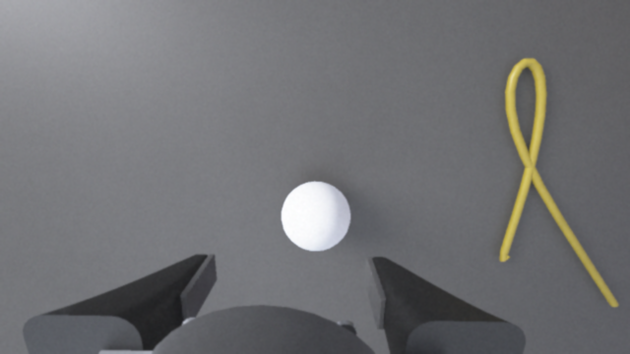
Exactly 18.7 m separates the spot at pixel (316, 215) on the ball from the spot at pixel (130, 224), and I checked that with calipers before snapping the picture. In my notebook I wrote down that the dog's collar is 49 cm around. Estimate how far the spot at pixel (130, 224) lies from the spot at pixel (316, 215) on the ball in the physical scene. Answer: About 18.7 cm, going by the photo. Is 18.7 m a typo?
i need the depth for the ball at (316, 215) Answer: That's 19.4 cm.
